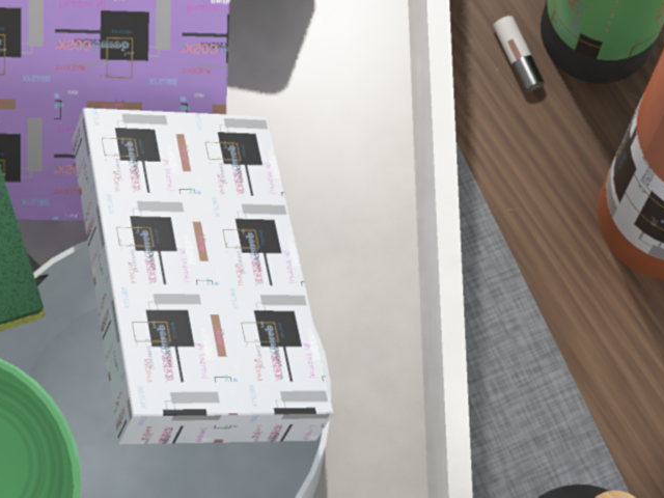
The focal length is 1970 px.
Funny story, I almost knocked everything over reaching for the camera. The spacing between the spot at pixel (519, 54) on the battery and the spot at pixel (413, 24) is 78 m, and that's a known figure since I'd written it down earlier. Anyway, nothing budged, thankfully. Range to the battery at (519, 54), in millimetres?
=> Roughly 1267 mm from the viewpoint.
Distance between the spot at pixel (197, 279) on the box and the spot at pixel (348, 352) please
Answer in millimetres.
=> Around 190 mm, point to point.
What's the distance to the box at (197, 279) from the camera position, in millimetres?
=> 1057 mm, roughly.
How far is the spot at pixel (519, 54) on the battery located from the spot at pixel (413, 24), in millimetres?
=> 78 m can't be right. It looks like about 78 mm.
